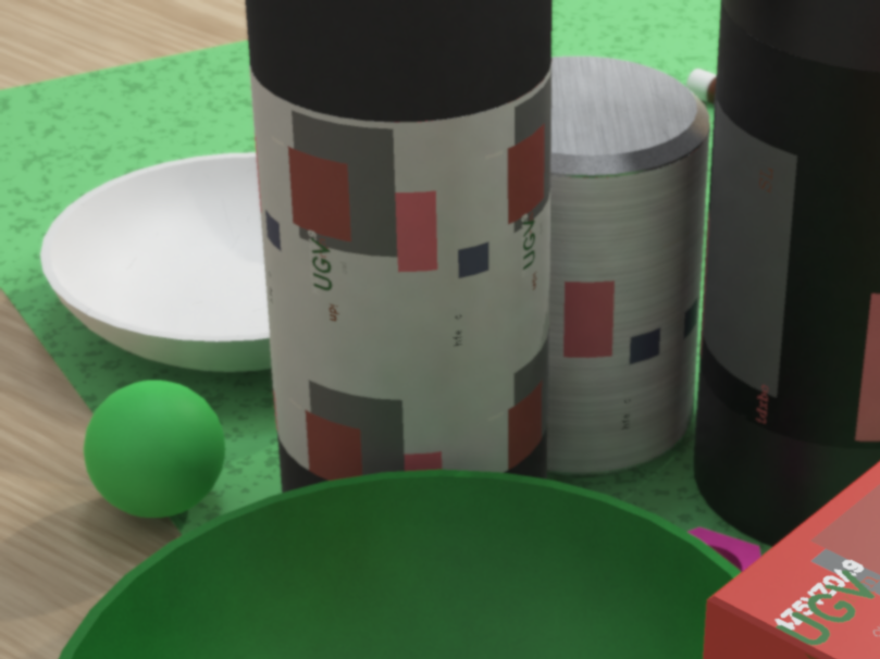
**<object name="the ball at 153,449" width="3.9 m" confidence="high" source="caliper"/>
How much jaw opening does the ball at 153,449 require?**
Roughly 3.9 cm. The 3.9 m figure must have the wrong number or unit.

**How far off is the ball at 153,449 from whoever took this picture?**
58.2 cm

